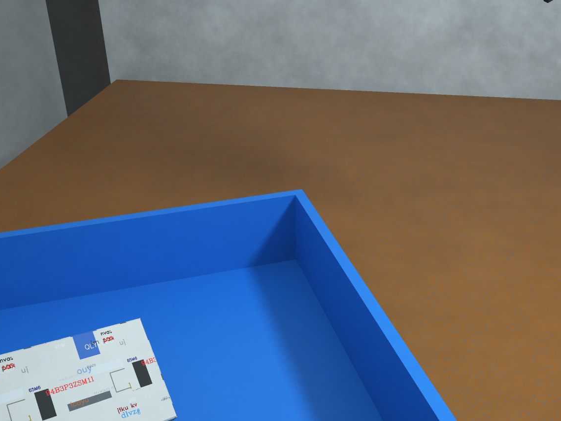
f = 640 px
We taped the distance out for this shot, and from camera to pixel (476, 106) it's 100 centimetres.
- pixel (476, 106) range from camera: 100 centimetres.
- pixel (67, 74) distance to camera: 272 centimetres.
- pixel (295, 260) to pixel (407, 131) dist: 37 centimetres.
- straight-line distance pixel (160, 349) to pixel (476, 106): 68 centimetres.
